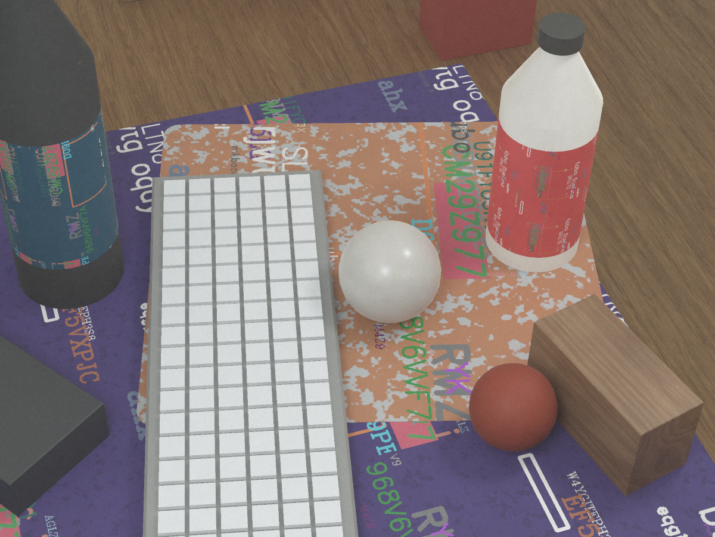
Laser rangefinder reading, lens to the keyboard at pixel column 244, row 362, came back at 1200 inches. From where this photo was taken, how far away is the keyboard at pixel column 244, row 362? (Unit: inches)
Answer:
That 1200 inches doesn't fit this picture. I'd estimate 37.2 inches.
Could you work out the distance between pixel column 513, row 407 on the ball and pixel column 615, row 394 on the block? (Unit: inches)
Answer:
2.5 inches
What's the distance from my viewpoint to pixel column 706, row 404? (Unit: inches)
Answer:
83.5 inches
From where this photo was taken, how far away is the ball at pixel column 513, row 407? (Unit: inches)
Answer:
34.4 inches
